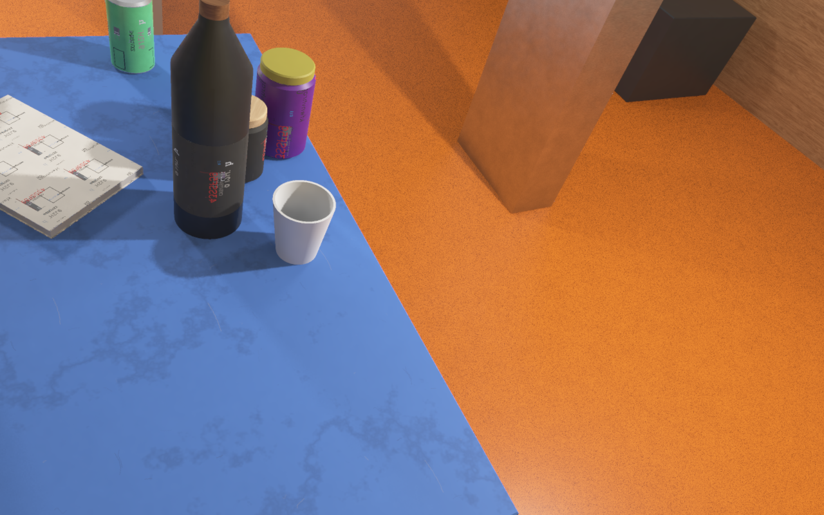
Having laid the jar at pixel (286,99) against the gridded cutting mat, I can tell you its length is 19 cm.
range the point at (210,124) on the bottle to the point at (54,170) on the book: 32.8 cm
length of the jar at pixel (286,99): 19 cm
